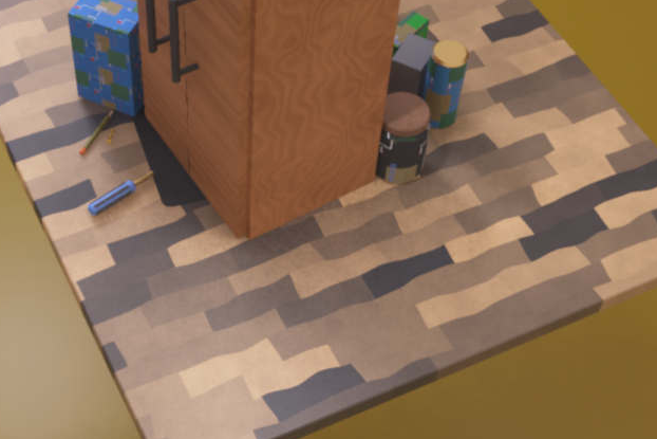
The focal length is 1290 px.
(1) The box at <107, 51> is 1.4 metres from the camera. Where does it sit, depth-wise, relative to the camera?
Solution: That's given as 1.4 metres.
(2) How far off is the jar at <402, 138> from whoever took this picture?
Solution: 1.37 metres.
